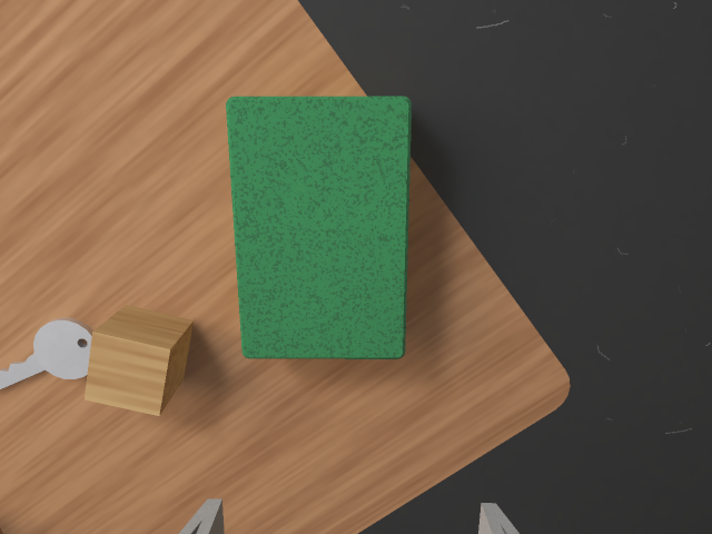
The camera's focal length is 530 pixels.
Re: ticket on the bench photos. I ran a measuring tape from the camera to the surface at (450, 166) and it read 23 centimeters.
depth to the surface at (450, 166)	23 centimeters
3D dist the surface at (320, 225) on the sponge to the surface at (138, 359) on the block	10 centimeters
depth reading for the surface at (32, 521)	28 centimeters
